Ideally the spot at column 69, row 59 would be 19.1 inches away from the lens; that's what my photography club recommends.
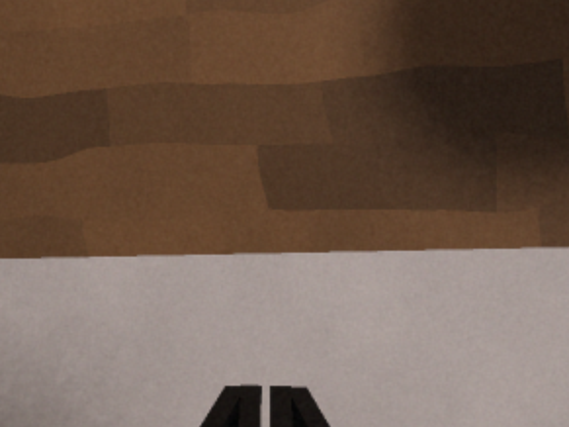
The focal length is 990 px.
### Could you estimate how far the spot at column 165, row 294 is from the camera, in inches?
The depth at the spot at column 165, row 294 is 11.4 inches.

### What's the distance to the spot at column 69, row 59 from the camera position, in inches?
Relative to the camera, the spot at column 69, row 59 sits at a depth of 10.9 inches.

